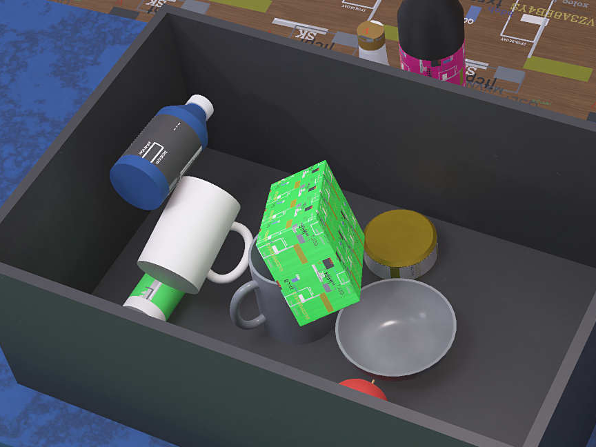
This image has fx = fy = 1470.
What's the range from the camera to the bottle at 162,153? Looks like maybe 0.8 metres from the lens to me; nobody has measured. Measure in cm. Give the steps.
Real size ≈ 15.0 cm
Edges: (125, 199), (206, 98)
Apparent size = sqrt((206 - 125)^2 + (199 - 98)^2) = 129 px
Distance from the camera = focal length * real size / apparent size = 1470 * 15.0 / 129 = 170.9 cm
